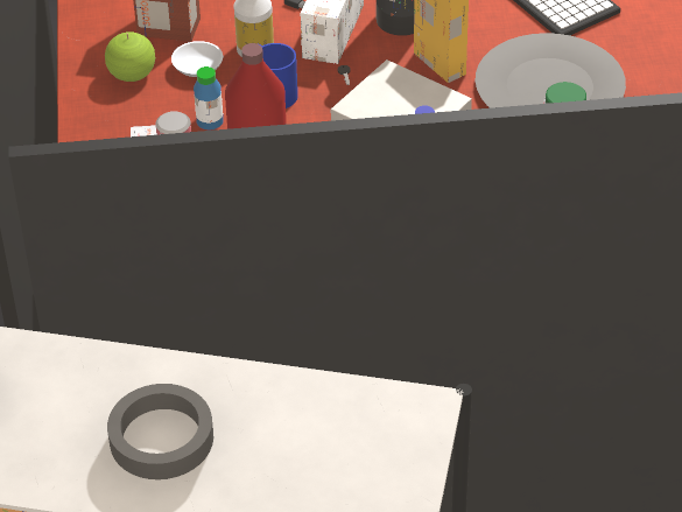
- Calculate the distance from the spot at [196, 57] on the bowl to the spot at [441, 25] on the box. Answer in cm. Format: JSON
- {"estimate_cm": 42}
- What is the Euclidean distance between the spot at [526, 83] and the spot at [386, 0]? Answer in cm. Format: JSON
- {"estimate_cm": 28}
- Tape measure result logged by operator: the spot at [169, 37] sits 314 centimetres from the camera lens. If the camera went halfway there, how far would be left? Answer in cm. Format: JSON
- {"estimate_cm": 157}
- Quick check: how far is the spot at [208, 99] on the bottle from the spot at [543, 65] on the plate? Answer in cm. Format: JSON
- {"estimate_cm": 53}
